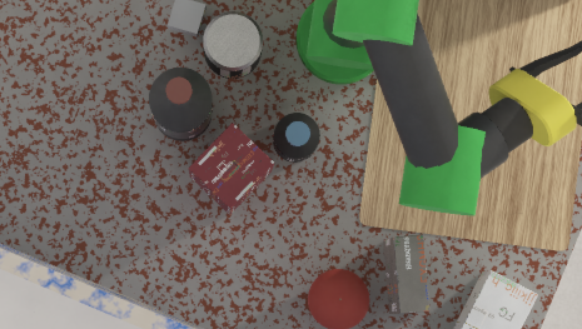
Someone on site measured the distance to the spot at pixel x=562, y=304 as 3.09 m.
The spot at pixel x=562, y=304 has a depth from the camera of 3.09 m.
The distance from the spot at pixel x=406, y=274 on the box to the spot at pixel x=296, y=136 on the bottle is 0.17 m.
